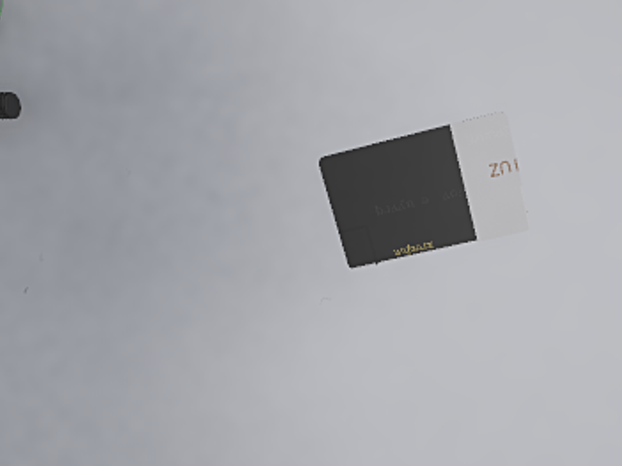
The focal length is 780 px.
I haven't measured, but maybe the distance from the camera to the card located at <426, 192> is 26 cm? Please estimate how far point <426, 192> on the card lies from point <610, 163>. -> 8.1 cm
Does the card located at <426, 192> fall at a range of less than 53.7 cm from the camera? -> Yes
